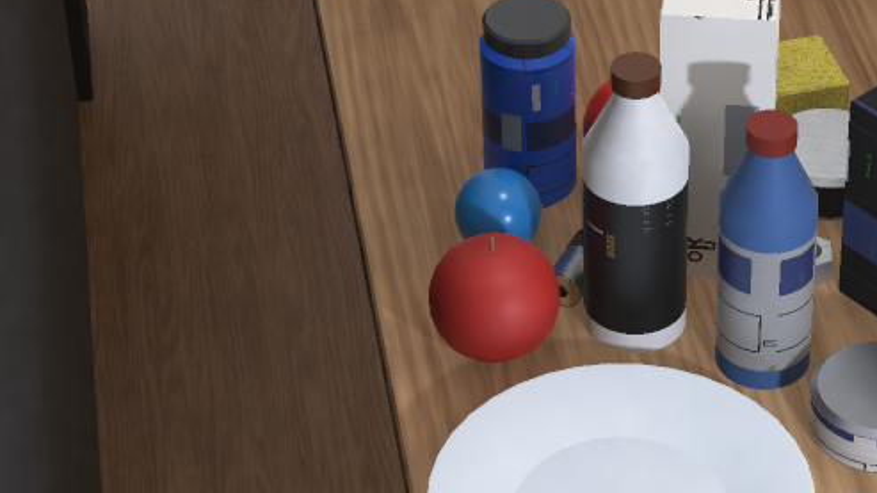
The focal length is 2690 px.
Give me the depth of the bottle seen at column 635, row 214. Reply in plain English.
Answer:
The bottle seen at column 635, row 214 is at a depth of 1.61 meters.
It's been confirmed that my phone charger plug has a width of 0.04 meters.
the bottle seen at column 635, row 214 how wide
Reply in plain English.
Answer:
Width-wise, the bottle seen at column 635, row 214 comes in at 0.06 meters.
